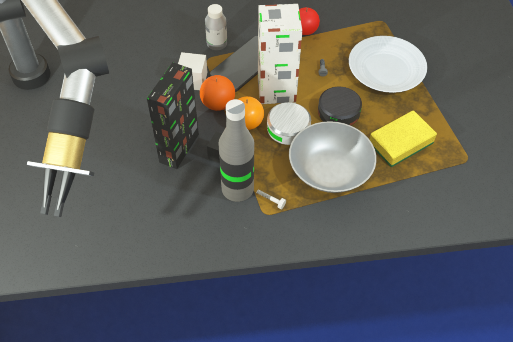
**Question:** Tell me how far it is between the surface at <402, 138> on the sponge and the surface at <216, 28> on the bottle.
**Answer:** Close to 0.45 m.

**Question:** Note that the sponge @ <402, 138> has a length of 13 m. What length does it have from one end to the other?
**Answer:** It looks closer to 0.11 m, so I'd double-check that 13 m.

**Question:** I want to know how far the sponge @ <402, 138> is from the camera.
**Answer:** 1.25 m from the camera.

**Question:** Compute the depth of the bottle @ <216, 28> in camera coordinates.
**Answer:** About 1.37 m from the camera.

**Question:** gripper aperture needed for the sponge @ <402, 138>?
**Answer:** Close to 0.08 m.

